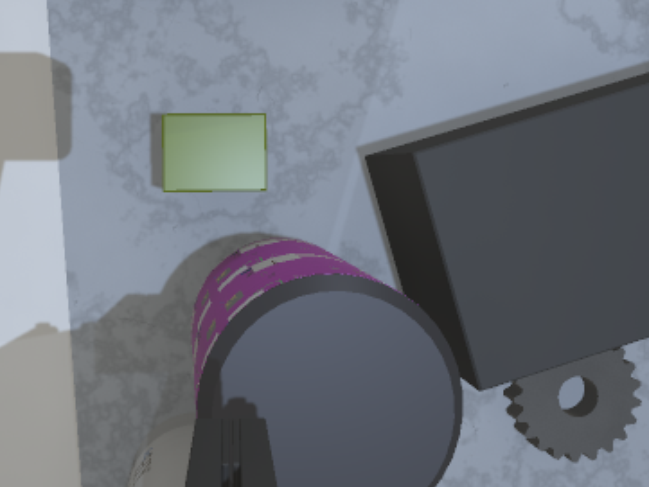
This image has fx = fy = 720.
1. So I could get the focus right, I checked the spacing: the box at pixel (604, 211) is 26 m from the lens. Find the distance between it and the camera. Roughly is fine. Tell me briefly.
26 m can't be right. It looks like about 26 cm.
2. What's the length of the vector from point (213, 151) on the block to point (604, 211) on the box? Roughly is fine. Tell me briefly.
Straight line: 14 cm.
